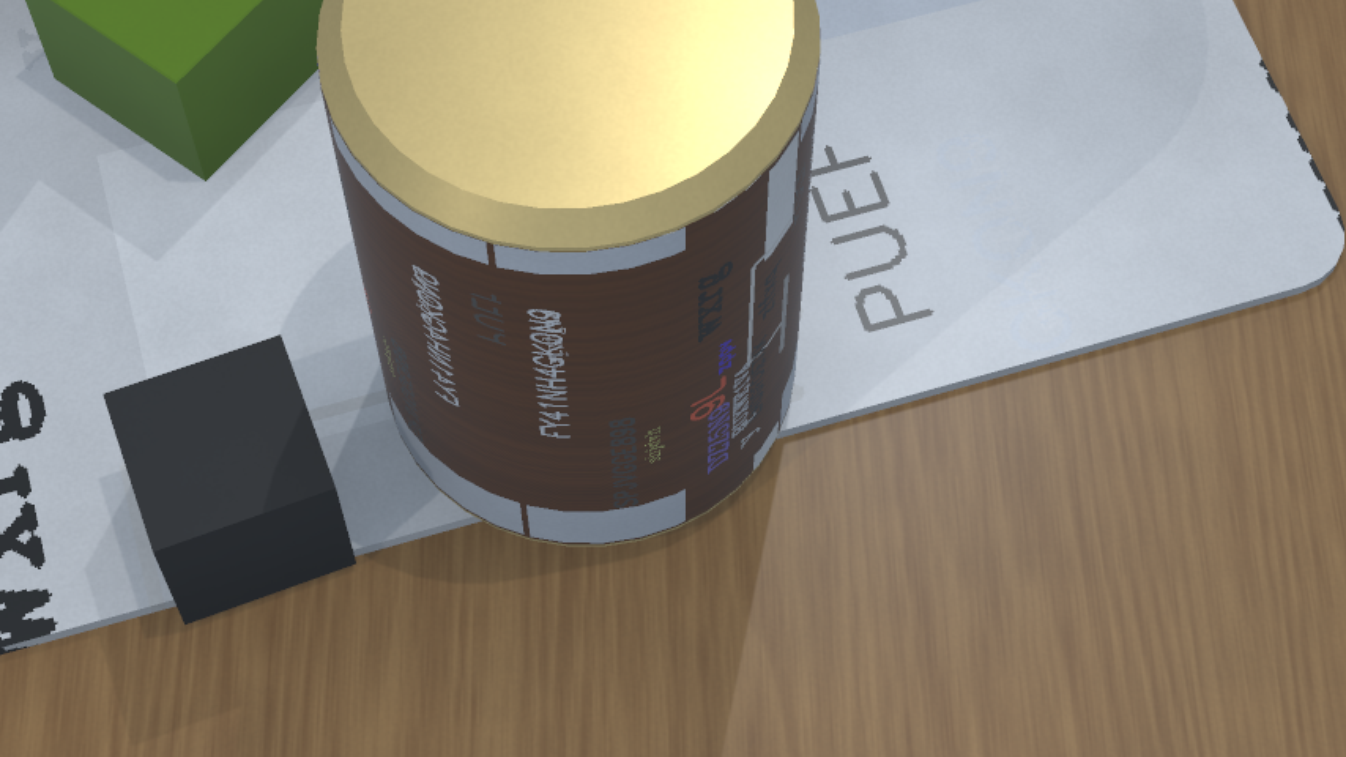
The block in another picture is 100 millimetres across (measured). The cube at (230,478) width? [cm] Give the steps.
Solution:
Depth ≈ 42.1 cm
Endpoints: (140, 510), (321, 450)
Span in pixels = sqrt((321 - 140)^2 + (510 - 450)^2) = 191 px
Focal length ≈ 2560 px
True span = depth * span in pixels / focal length = 42.1 * 191 / 2560 = 3.1 cm
